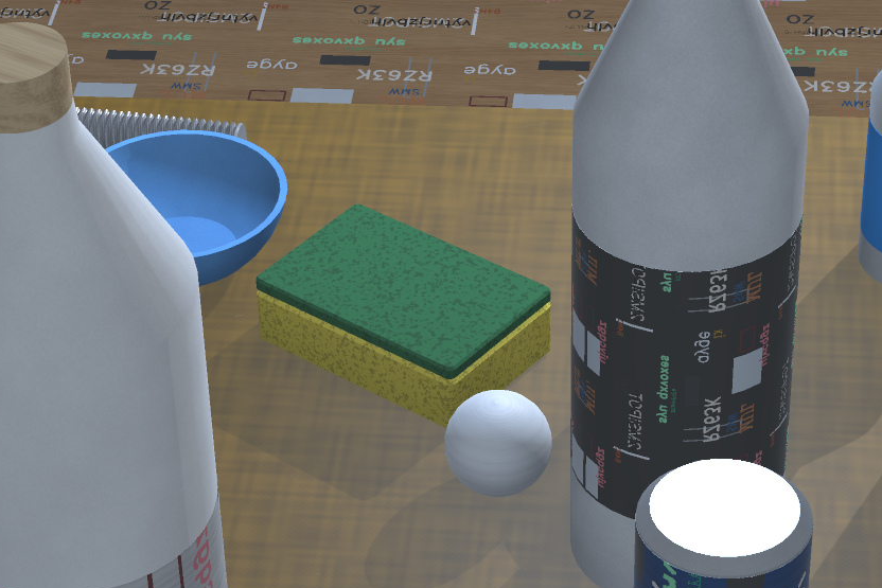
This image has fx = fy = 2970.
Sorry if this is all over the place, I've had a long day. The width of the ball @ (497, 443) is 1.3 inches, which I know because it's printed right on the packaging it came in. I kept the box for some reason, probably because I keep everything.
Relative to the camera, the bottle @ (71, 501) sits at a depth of 27.6 inches.
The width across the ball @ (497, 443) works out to 1.3 inches.
